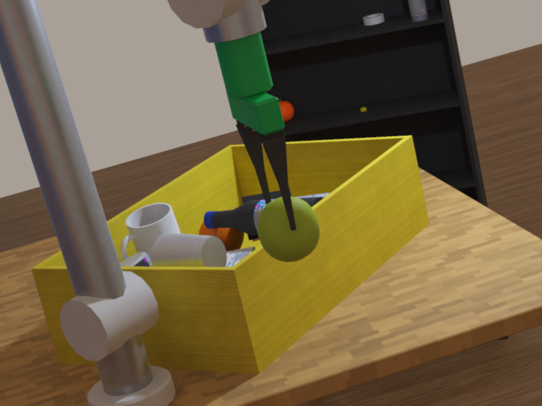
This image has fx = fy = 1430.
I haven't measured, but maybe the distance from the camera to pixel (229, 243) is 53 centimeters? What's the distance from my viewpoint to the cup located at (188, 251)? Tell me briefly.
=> Around 223 centimeters.
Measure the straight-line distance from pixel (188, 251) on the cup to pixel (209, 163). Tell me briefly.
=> About 50 centimeters.
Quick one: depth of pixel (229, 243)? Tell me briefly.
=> The depth is 249 centimeters.
